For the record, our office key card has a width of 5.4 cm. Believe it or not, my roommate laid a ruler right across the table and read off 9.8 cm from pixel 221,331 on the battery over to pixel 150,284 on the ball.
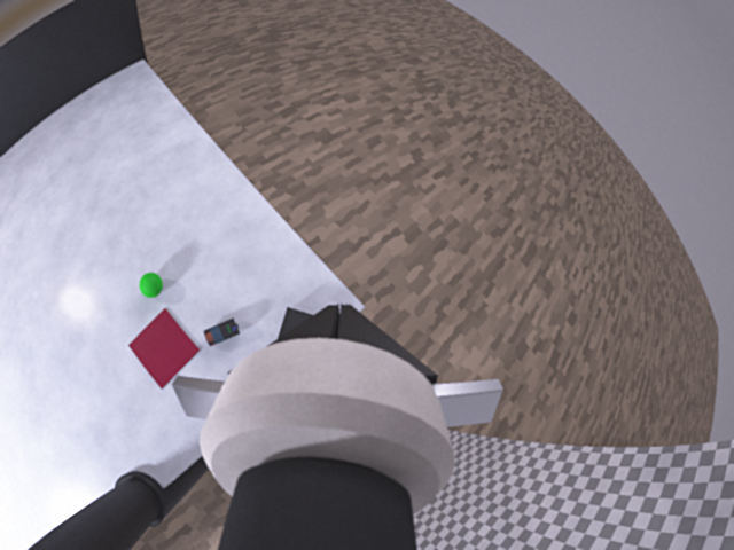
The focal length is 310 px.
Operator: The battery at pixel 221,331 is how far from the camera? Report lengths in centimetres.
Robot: ~29.2 centimetres
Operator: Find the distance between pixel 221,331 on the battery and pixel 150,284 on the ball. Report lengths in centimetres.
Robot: 9.8 centimetres
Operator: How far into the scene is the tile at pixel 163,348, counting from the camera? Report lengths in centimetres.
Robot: ~28 centimetres
